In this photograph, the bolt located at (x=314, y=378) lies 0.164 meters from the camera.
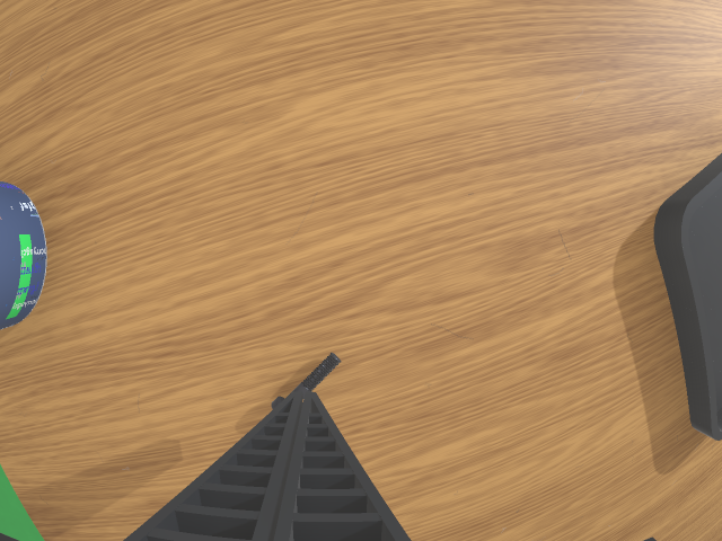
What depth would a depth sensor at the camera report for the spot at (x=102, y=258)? 0.158 meters
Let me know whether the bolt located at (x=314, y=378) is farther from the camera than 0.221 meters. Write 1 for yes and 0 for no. 0
